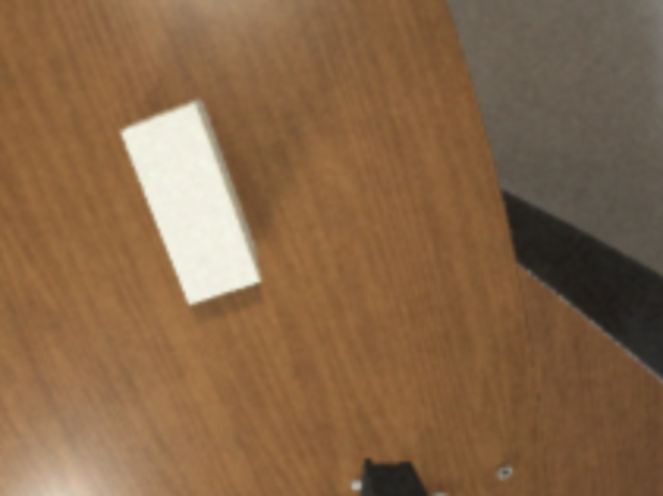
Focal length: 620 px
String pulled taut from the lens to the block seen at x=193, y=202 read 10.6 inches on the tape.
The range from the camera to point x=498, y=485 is 16.3 inches.
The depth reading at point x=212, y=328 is 13.6 inches.
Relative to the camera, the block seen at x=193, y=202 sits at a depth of 10.6 inches.
